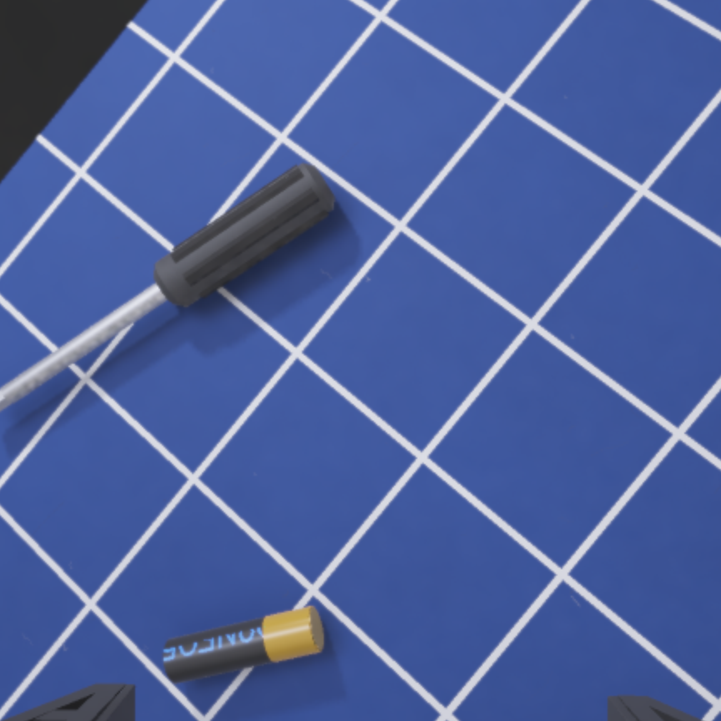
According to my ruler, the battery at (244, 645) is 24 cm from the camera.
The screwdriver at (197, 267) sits 26.1 cm from the camera.
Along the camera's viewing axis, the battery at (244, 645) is 24 cm out.
